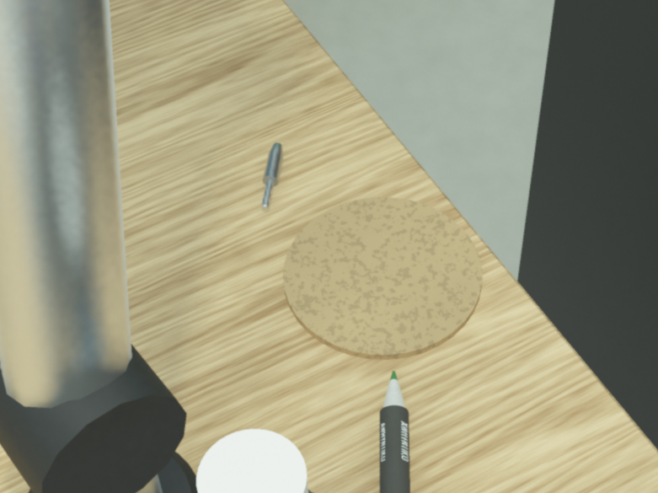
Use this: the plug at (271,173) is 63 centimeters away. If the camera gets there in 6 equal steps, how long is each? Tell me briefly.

That comes to 10.5 centimeters.

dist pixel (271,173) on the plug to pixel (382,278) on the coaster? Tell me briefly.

It comes to 8.4 centimeters.

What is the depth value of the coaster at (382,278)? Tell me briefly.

The depth is 59.1 centimeters.

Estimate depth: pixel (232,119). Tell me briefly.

Depth: 66.6 centimeters.

